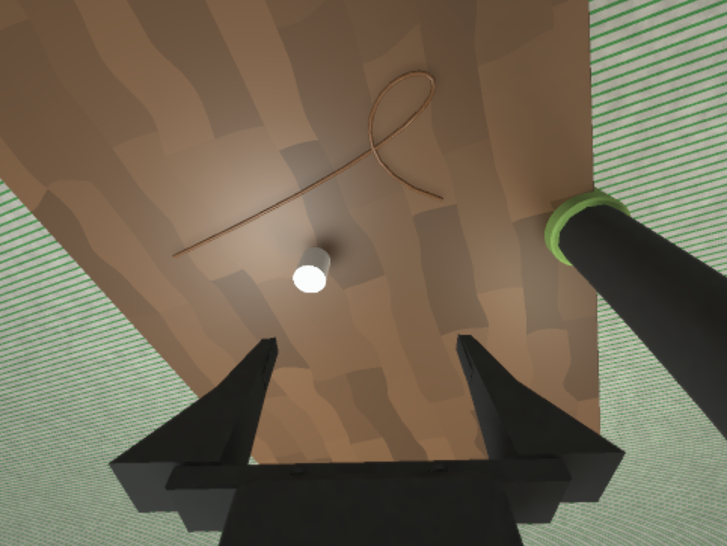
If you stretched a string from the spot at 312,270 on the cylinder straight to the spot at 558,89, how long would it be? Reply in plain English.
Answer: I get 32.1 cm.
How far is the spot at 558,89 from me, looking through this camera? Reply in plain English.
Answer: Estimated at 33.8 cm.
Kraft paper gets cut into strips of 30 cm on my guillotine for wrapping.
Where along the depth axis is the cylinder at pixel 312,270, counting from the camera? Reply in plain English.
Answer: 40.7 cm or so.
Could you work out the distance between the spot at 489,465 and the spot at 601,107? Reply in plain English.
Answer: The distance is about 148.9 cm.
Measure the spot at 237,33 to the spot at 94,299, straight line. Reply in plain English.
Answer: My estimate is 186.6 cm.
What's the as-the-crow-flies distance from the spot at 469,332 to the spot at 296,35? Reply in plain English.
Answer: It comes to 42.6 cm.
